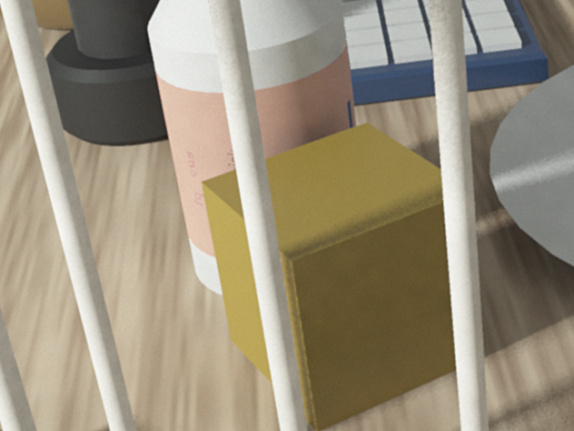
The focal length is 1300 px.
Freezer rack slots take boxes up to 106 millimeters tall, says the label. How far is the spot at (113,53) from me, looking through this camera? 544 millimeters
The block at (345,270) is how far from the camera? 351 millimeters
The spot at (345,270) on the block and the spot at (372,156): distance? 49 millimeters
